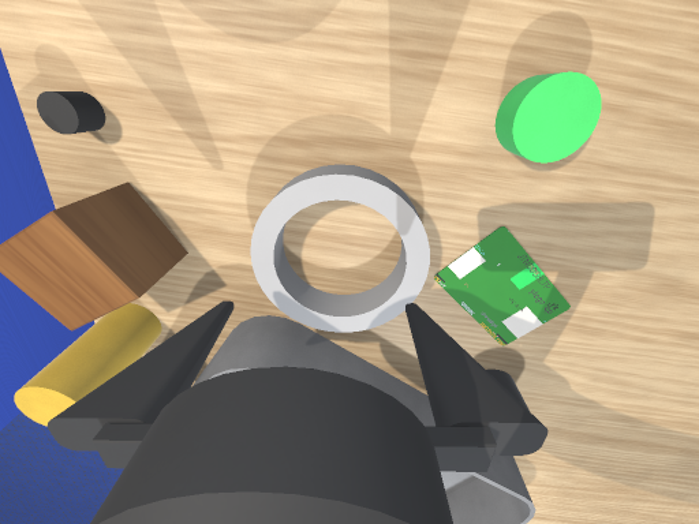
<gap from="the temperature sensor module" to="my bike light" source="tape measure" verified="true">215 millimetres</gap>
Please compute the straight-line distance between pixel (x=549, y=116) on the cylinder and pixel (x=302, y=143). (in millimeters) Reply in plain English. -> Taking depth into account, pixel (x=549, y=116) on the cylinder and pixel (x=302, y=143) are 119 millimetres apart.
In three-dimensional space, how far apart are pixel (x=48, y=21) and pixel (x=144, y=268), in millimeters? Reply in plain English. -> Between pixel (x=48, y=21) and pixel (x=144, y=268), the distance is 123 millimetres.
